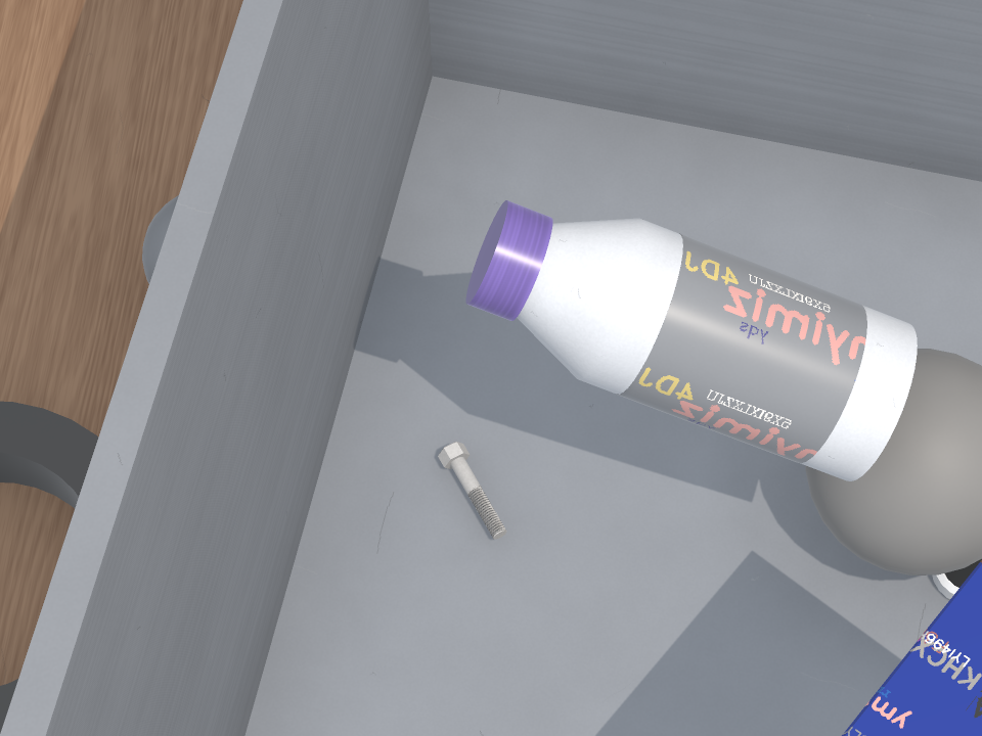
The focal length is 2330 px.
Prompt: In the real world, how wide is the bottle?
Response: roughly 4.6 cm

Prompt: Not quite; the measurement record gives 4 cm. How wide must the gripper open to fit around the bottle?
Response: 4 cm

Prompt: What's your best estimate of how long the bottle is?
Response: roughly 10.5 cm

